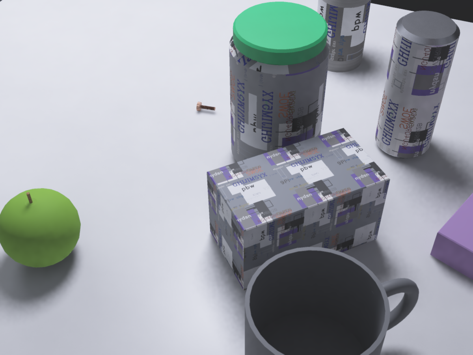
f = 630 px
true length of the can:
139mm.
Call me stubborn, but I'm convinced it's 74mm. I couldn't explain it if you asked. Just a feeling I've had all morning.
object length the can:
139mm.
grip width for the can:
52mm.
